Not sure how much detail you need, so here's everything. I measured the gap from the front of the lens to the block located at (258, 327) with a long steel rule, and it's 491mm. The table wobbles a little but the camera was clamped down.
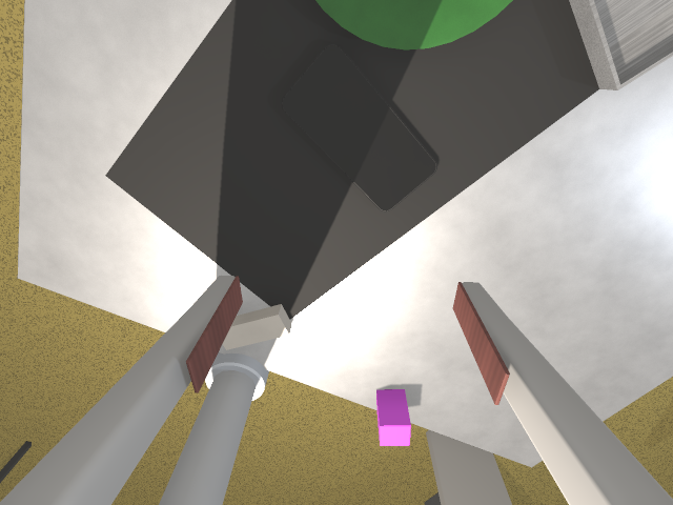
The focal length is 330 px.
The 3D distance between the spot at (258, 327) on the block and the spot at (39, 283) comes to 341mm.
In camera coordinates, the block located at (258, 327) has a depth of 491mm.
